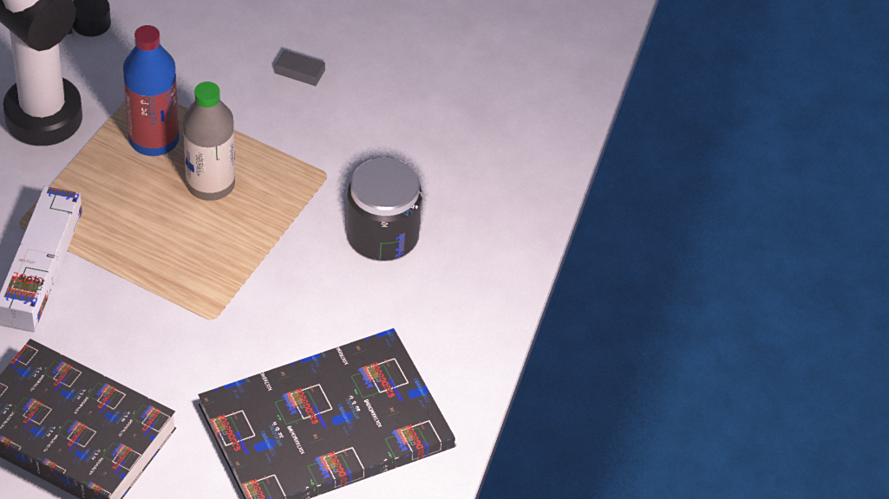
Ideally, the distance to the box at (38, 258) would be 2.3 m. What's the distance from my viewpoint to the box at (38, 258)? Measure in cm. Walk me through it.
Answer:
True size ≈ 5.4 cm
Edge pixels: (17, 250), (60, 266)
Size in pixels = √((60 − 17)² + (266 − 250)²) = 46 px
Focal length ≈ 2380 px
Depth = focal length × true size ÷ size in pixels = 2380 × 5.4 ÷ 46 = 279.4 cm
